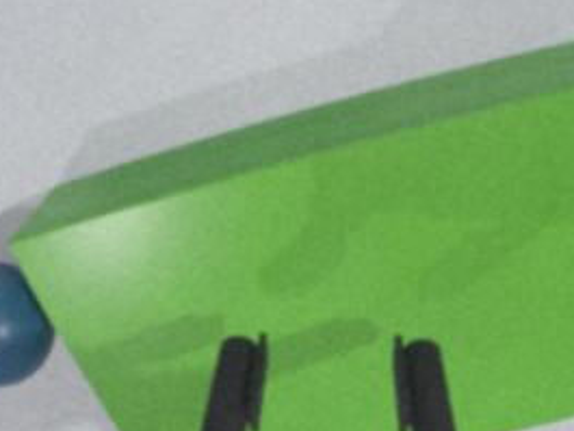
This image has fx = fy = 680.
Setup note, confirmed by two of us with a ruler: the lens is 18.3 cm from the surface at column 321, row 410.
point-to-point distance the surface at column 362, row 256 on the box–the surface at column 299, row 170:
2.7 cm
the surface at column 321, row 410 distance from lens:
18.3 cm
